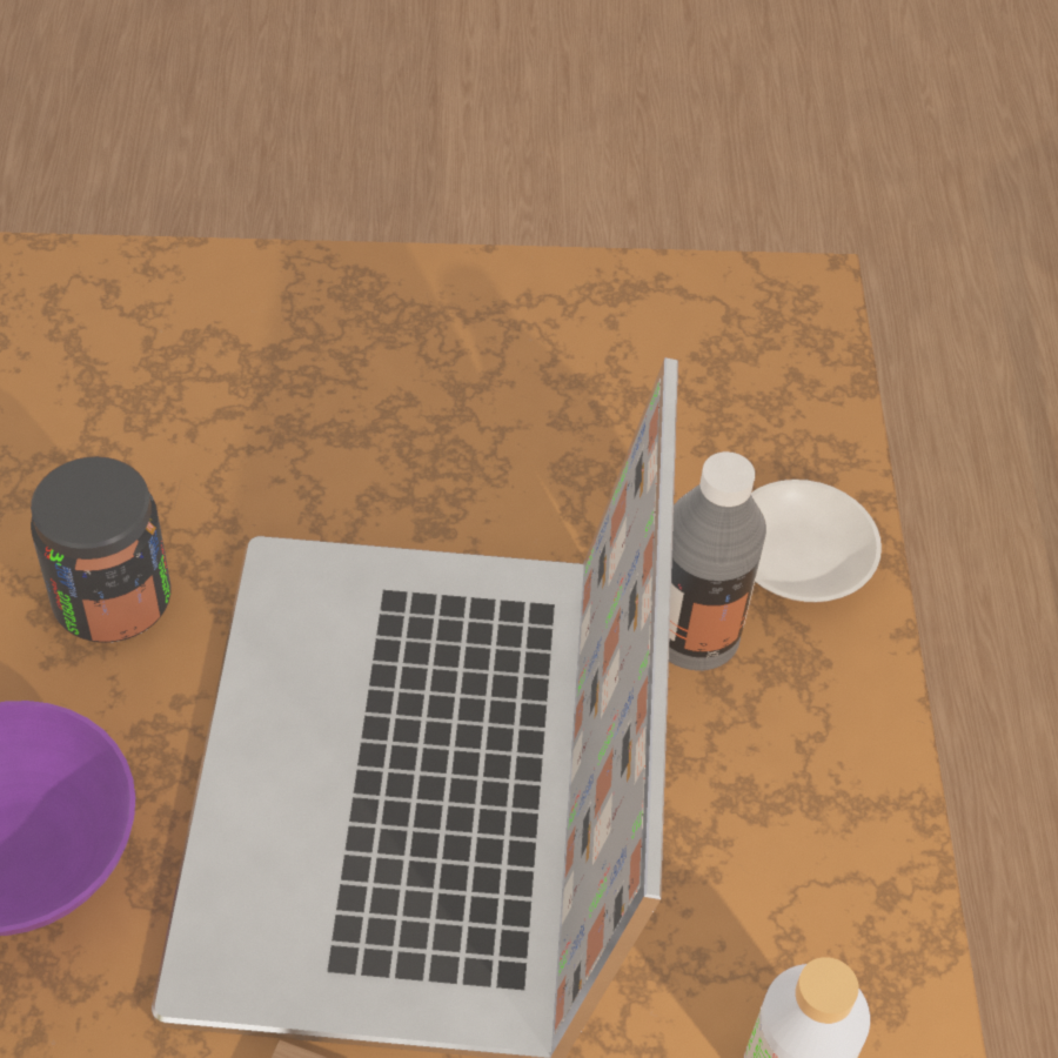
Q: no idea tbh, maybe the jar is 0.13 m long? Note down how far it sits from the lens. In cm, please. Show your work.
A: Actual size ≈ 12.0 cm
Edges: (81, 457), (118, 641)
Size in the image = √((118 − 81)² + (641 − 457)²) = 188 px
Focal length ≈ 1880 px
Depth = focal length × actual size / size in the image = 1880 × 12.0 / 188 = 120.0 cm
